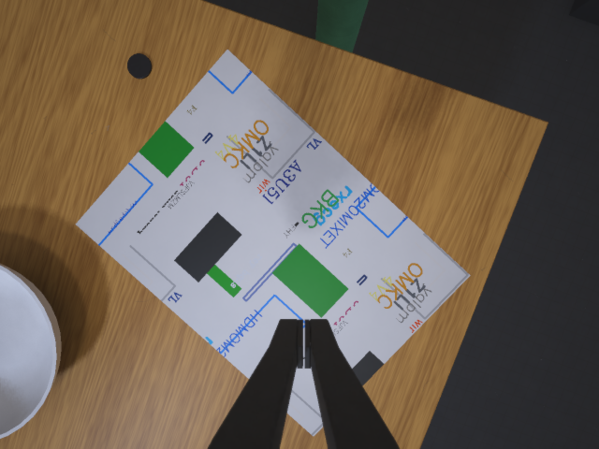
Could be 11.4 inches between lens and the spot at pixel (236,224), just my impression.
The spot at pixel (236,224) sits 10 inches from the camera.
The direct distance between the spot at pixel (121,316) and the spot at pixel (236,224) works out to 5.5 inches.
